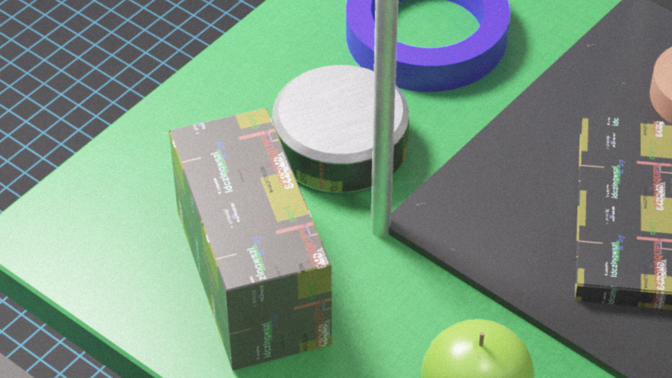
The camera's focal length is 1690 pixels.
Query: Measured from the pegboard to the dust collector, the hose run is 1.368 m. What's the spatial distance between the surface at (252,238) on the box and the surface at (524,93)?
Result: roughly 0.254 m
